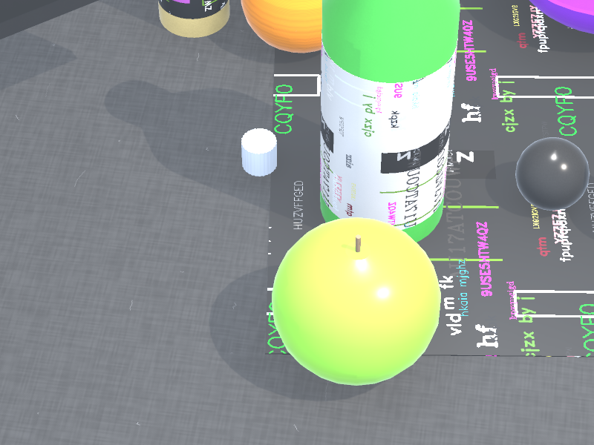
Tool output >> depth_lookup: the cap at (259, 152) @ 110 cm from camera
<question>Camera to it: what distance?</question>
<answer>110 cm</answer>
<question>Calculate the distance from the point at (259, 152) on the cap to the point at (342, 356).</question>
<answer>around 18.7 cm</answer>
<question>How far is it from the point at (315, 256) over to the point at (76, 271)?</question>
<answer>around 17.1 cm</answer>
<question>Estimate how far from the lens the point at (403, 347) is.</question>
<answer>around 96.3 cm</answer>
